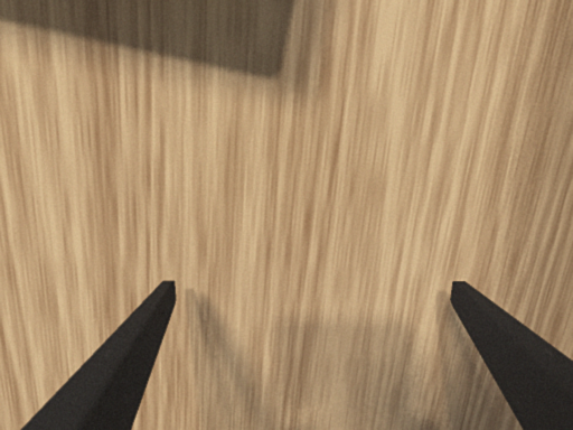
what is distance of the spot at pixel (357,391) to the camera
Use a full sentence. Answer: The z-distance from the camera to the spot at pixel (357,391) is 168 mm.
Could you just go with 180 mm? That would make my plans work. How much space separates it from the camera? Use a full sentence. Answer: The range from the camera to the spot at pixel (357,391) is 168 mm.
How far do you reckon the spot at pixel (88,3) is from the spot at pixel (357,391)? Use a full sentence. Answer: Going straight from the spot at pixel (88,3) to the spot at pixel (357,391) covers 148 mm.
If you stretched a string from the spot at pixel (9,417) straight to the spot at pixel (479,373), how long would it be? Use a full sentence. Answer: In the real scene, the spot at pixel (9,417) and the spot at pixel (479,373) are separated by 166 mm, point to point.
